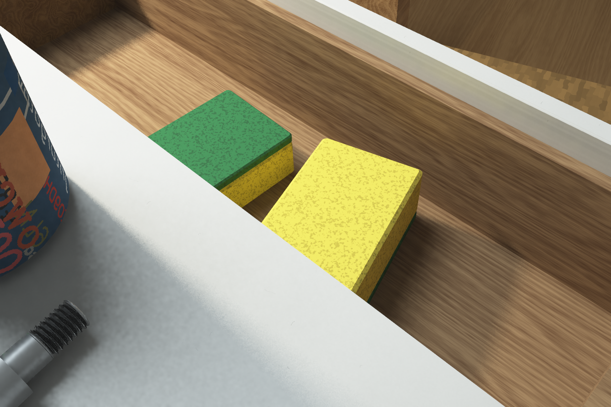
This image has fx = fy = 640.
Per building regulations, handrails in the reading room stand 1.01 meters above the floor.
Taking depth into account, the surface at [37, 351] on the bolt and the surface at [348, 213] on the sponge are 0.17 meters apart.
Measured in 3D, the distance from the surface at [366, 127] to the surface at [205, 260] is 0.18 meters.
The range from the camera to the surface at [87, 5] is 0.51 meters.
